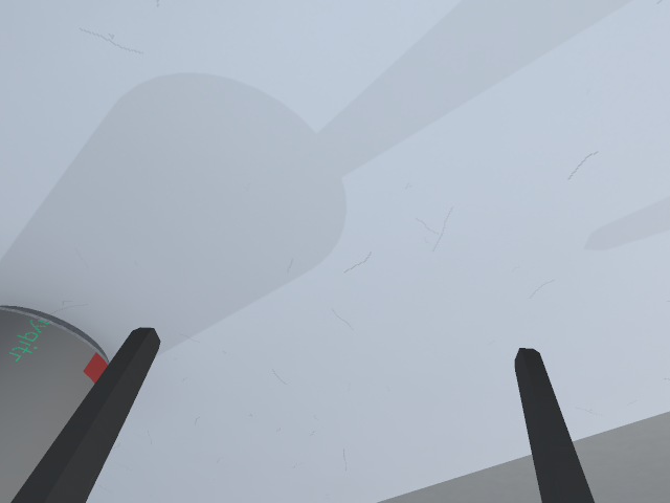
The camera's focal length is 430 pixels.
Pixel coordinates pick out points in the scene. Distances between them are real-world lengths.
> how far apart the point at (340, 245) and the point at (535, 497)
~2807 millimeters
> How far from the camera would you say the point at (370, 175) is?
~99 millimeters
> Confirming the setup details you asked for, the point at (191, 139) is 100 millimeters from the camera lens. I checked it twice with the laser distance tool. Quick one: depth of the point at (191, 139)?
100 millimeters
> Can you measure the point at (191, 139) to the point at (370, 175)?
~41 millimeters
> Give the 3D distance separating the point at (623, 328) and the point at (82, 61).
~150 millimeters
